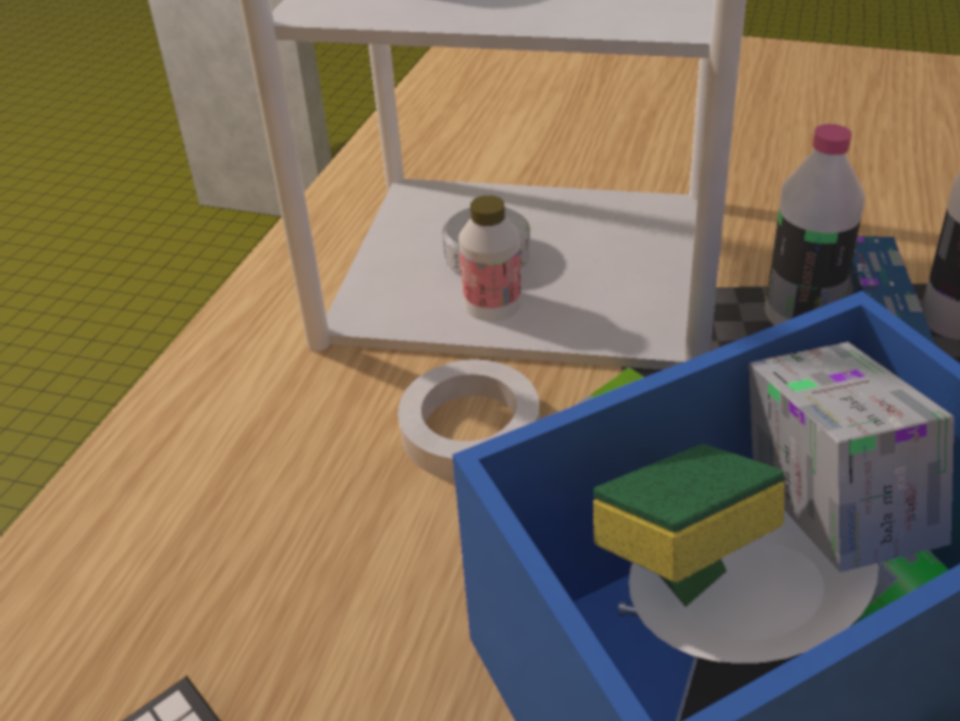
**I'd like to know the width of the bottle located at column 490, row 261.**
5.1 centimetres.

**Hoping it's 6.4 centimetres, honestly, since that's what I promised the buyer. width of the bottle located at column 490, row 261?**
5.1 centimetres.

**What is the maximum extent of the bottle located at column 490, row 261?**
11.5 centimetres.

